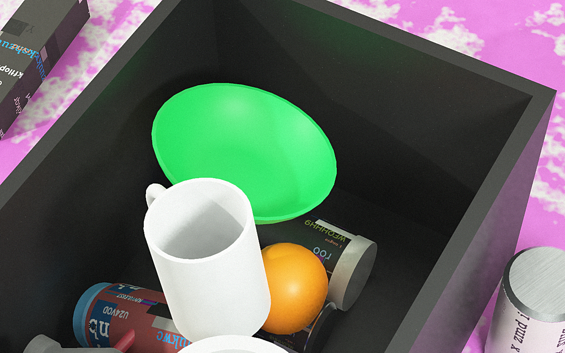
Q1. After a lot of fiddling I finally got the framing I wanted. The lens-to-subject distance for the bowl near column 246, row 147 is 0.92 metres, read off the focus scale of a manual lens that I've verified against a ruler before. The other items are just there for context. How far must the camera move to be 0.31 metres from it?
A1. It works out to 0.61 metres.

